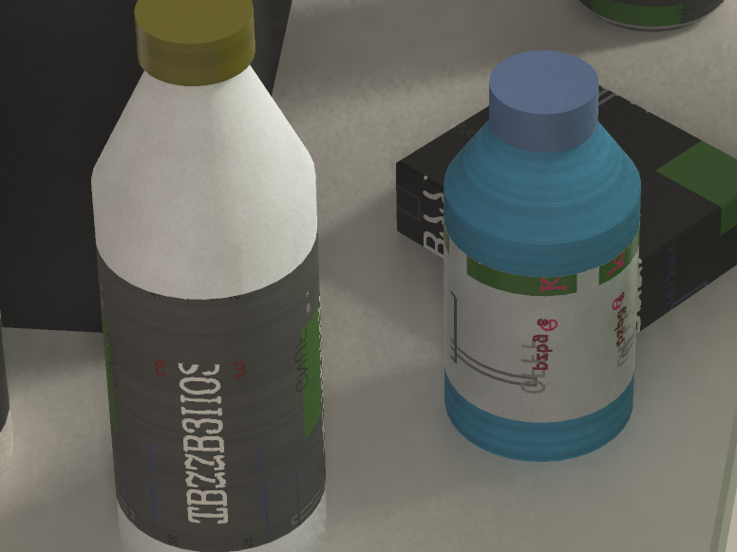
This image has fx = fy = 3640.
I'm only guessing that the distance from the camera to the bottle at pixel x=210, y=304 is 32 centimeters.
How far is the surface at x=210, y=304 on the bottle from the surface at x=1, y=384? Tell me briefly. Somewhere around 11.1 centimeters.
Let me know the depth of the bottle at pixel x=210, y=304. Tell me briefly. Approximately 94 centimeters.
